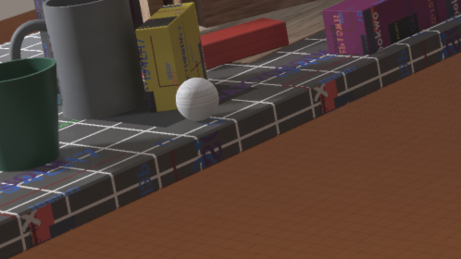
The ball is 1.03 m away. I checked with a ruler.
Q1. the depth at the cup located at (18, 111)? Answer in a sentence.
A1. The cup located at (18, 111) is at a depth of 0.99 m.

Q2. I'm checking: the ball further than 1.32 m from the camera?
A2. no

